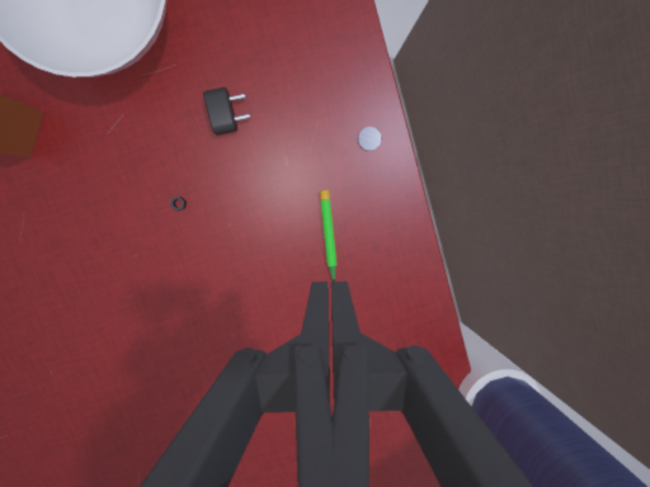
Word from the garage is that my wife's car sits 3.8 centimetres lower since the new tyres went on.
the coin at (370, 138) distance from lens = 32.3 centimetres
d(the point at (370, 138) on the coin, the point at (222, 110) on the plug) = 14.5 centimetres
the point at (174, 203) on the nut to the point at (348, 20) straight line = 25 centimetres
